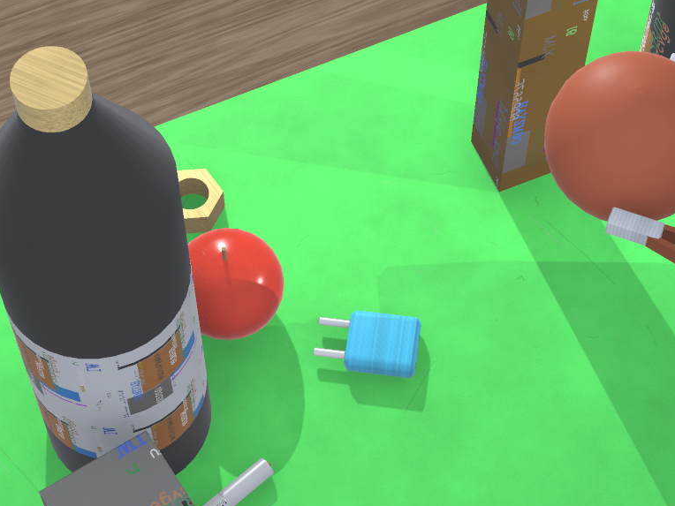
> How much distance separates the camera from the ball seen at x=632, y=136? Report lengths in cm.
It's 66 centimeters away.
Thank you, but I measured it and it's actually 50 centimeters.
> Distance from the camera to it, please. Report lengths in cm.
The depth is 50 centimeters.
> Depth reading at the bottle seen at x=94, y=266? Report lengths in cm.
The camera is 56 centimeters from the bottle seen at x=94, y=266.
